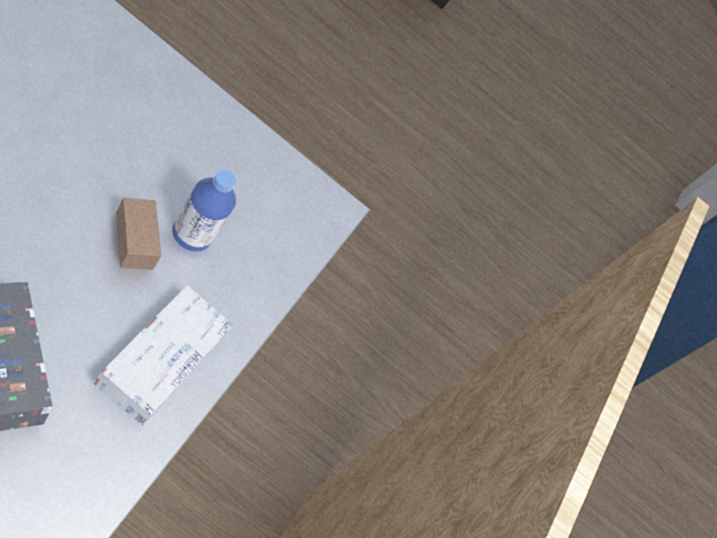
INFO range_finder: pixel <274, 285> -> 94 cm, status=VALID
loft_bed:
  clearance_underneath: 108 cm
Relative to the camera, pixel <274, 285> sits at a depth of 94 cm.
